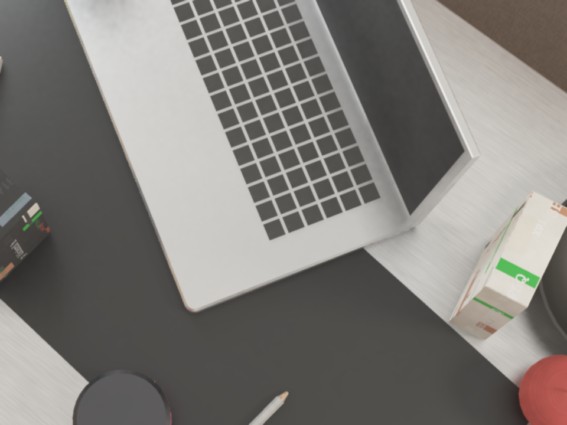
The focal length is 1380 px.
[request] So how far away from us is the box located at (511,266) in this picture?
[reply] 110.3 cm or so.
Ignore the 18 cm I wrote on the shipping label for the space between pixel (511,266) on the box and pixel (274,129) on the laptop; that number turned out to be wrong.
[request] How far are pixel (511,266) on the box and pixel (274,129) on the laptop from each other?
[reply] Around 29.2 cm.
